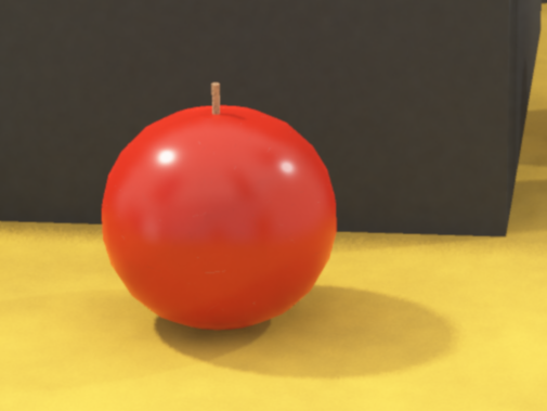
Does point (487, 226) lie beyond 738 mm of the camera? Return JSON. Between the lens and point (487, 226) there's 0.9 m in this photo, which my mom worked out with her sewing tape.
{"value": true}

